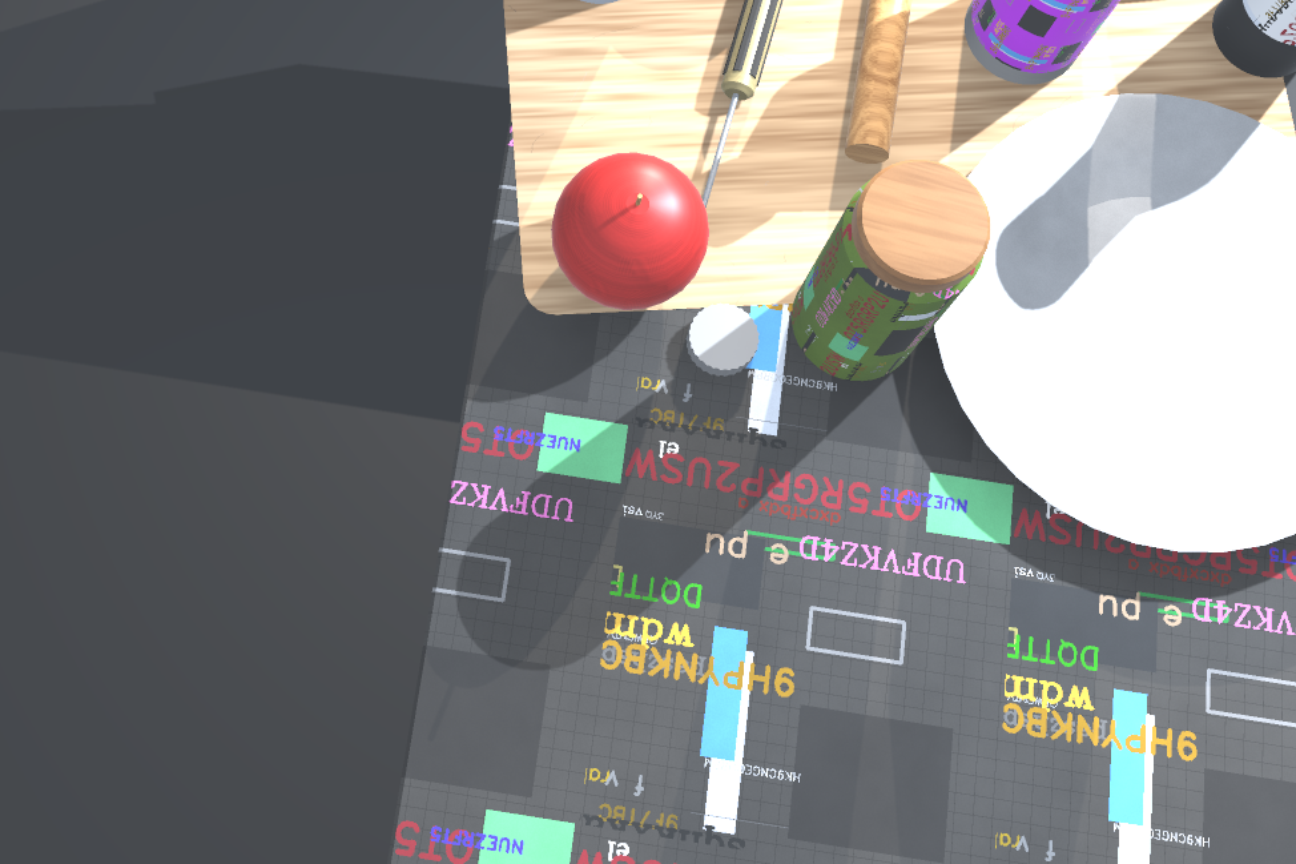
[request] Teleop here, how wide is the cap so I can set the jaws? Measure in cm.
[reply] 3.8
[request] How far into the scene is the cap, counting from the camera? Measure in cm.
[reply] 95.8
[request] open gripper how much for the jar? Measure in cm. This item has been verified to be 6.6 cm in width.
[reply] 6.6
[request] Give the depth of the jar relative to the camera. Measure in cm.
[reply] 80.7
